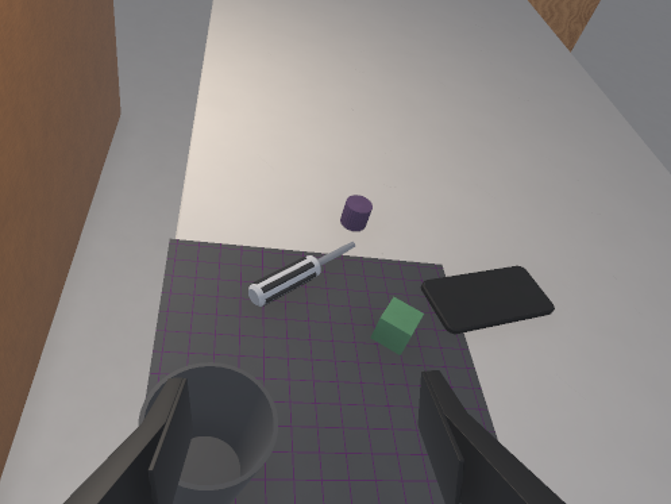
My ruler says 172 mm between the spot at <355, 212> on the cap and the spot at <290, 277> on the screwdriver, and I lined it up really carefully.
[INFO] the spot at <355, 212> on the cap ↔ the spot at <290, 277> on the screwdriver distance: 172 mm
